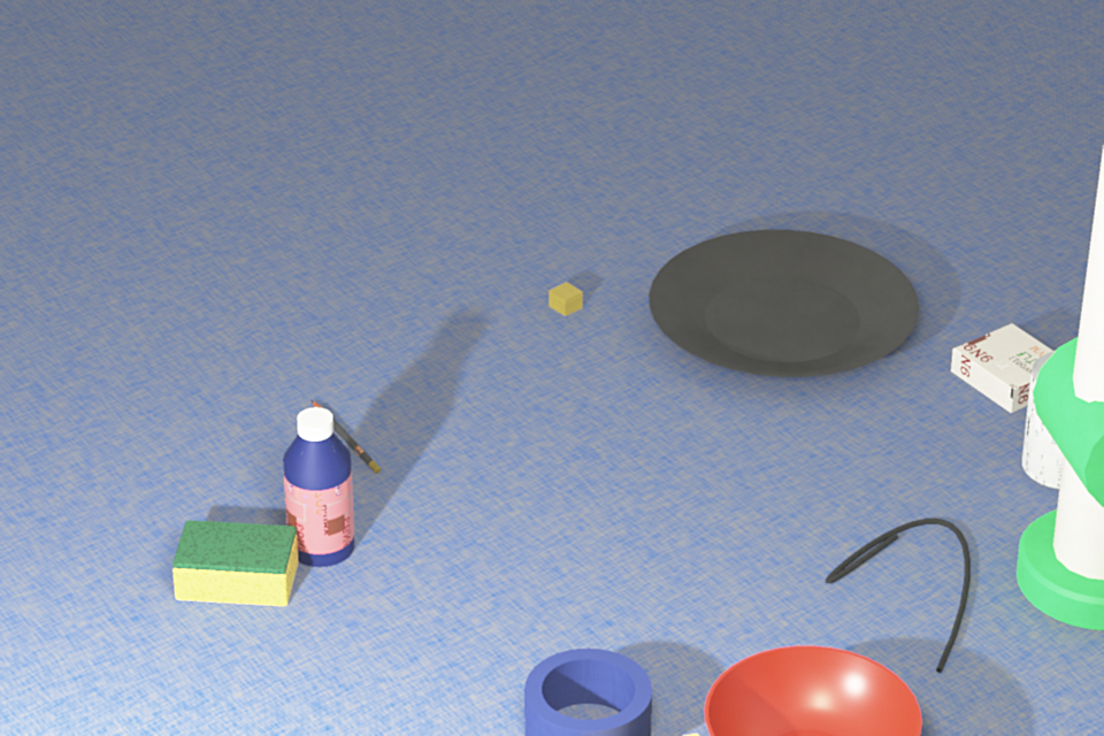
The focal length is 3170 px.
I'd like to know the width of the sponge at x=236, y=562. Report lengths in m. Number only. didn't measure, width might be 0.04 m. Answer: 0.07
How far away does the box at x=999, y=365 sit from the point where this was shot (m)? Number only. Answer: 2.98
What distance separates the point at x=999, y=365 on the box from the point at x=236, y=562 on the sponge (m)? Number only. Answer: 0.76
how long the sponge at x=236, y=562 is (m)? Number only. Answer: 0.11
